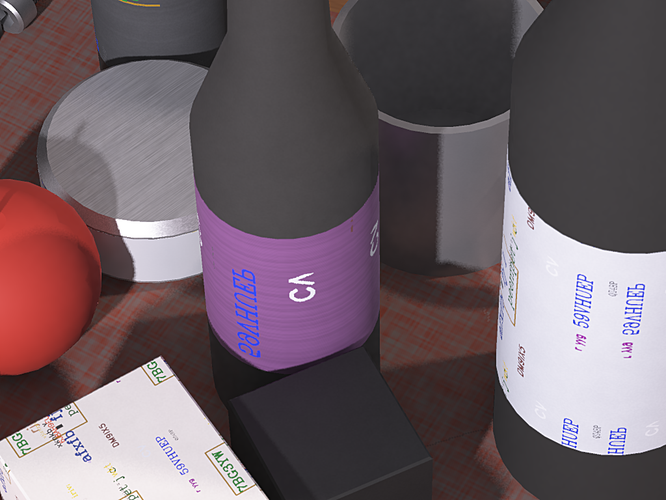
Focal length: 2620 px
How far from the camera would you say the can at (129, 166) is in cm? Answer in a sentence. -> It's roughly 95.2 cm from the lens.
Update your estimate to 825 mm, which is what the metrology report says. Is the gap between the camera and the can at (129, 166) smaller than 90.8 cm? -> yes
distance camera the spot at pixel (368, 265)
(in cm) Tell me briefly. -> 75.1 cm from the camera.
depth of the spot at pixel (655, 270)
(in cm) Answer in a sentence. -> The depth is 68.2 cm.
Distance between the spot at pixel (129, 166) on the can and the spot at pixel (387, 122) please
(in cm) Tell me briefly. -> 9.2 cm
